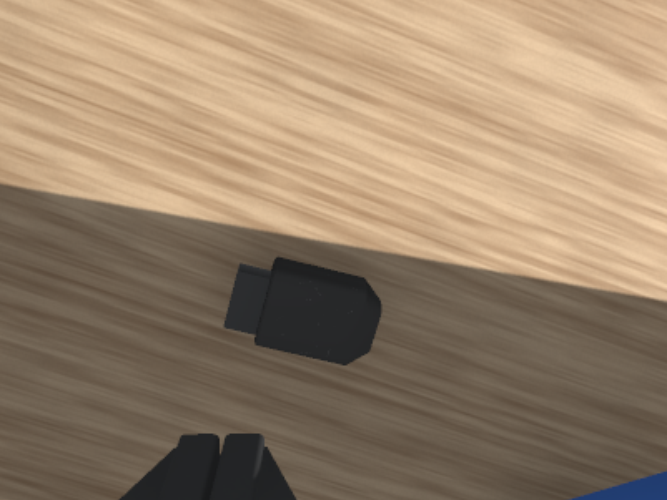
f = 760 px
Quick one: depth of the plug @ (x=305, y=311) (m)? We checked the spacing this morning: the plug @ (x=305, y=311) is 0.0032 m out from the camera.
Roughly 0.21 m. The 0.0032 m figure must have the wrong number or unit.
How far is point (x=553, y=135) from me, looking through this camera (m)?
0.22 m from the camera.
